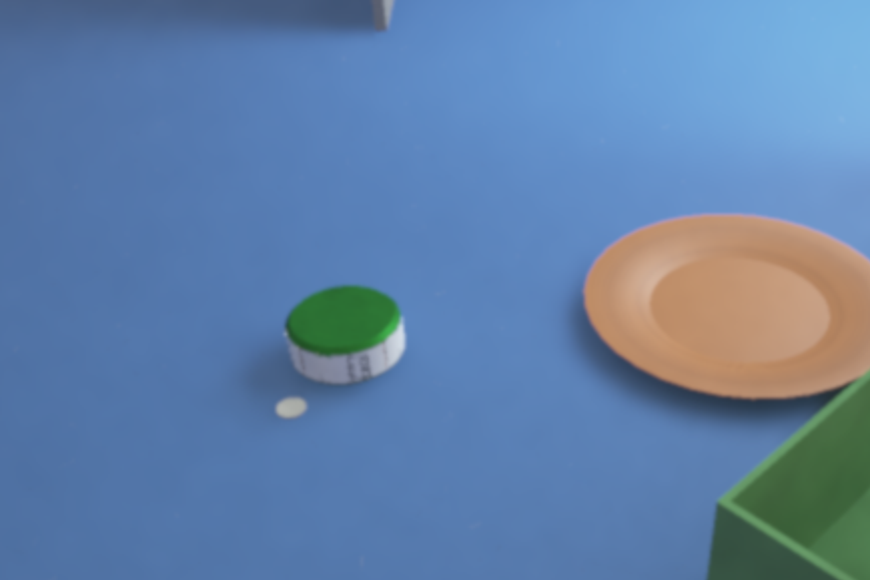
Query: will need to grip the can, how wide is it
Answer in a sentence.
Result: Width-wise, the can comes in at 81 mm.
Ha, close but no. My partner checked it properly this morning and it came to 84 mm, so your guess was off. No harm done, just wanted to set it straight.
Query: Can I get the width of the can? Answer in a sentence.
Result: In reality, the can is 84 mm wide.
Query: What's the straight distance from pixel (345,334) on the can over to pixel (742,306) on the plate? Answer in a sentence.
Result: The straight-line distance between pixel (345,334) on the can and pixel (742,306) on the plate is 321 mm.
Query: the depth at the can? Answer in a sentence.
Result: In camera coordinates, the can has a depth of 775 mm.
